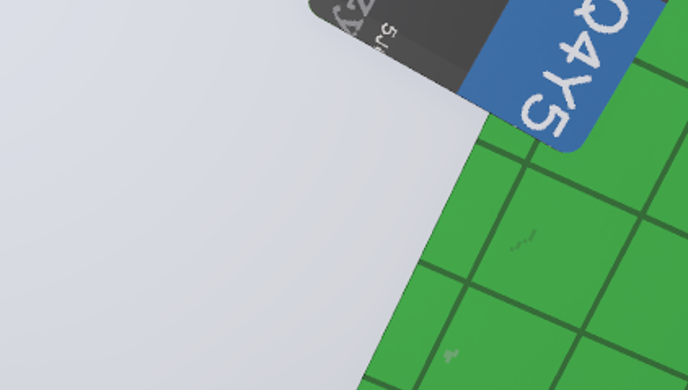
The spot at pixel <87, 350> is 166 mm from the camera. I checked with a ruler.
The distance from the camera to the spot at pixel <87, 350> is 166 mm.
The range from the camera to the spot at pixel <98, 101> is 162 mm.
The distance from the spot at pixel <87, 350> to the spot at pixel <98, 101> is 51 mm.
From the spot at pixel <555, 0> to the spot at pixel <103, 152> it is 94 mm.
